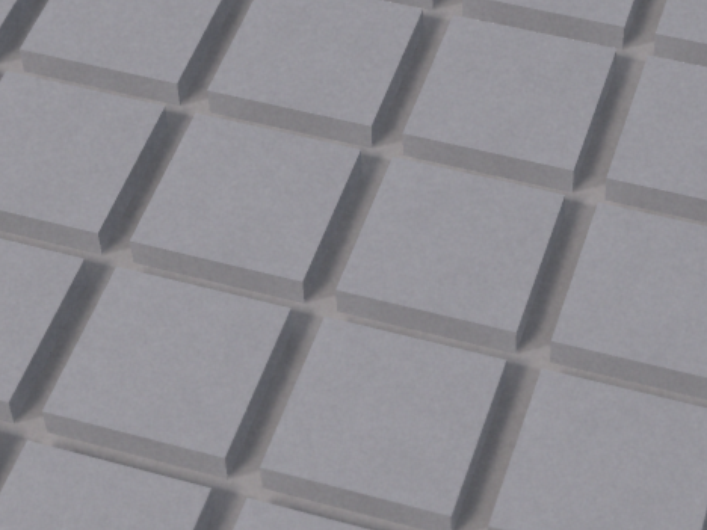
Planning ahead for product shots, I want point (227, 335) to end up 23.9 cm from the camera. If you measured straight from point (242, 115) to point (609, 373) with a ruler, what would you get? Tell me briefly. They're about 4.4 cm apart.
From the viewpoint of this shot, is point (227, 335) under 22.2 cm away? Yep
